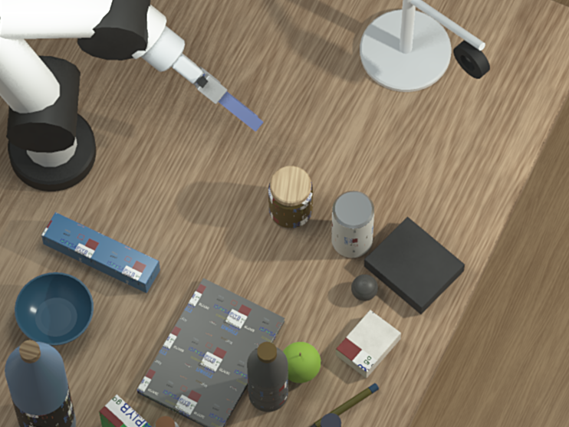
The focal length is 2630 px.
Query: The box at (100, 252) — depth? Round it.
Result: 4.2 metres
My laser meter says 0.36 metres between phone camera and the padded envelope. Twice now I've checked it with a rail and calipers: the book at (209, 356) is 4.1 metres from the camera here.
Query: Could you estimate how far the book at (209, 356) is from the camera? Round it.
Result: 4.1 metres
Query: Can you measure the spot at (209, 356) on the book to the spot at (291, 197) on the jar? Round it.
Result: 0.3 metres
